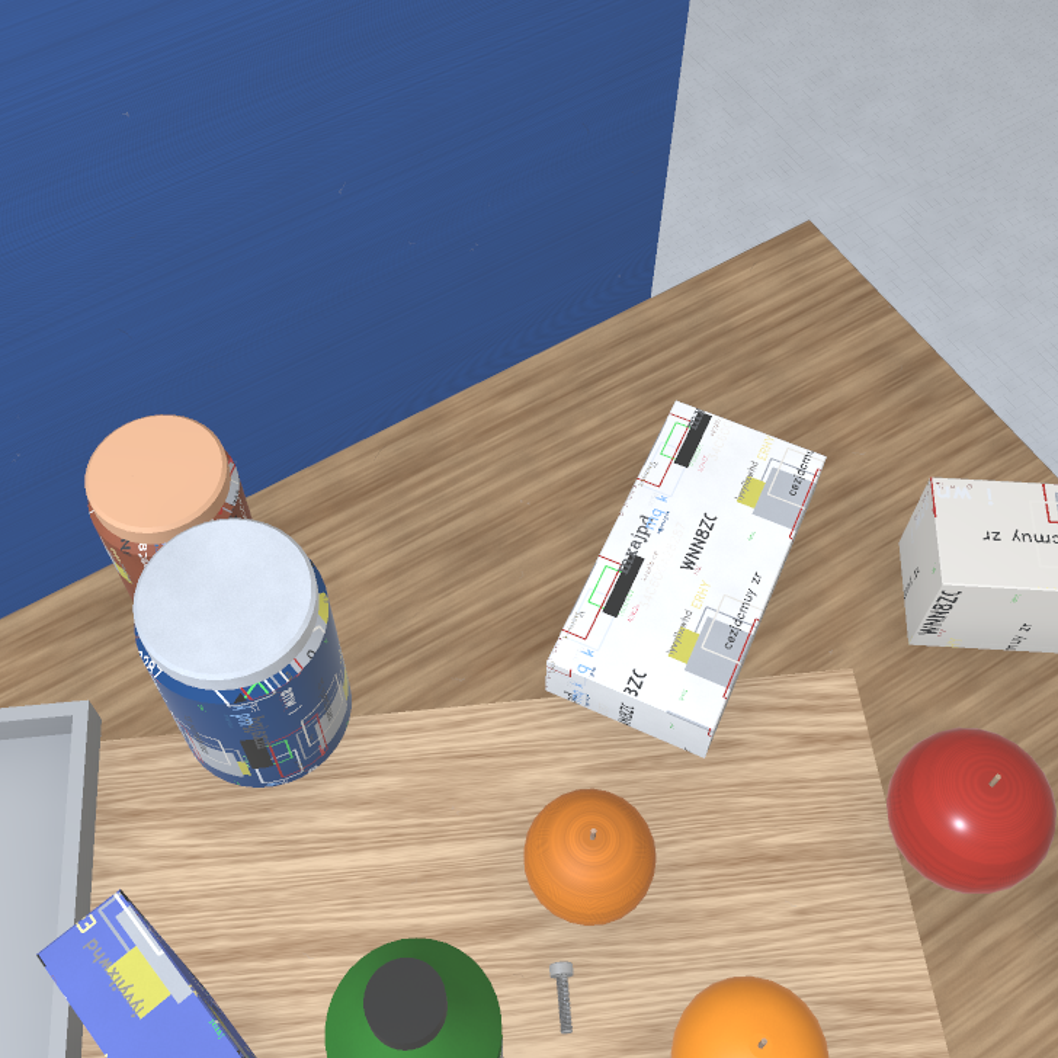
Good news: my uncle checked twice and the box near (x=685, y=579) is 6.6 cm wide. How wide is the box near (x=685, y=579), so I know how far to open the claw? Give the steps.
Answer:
Actual span ≈ 6.6 cm, as given
There's nothing to calculate: the width is 6.6 cm.
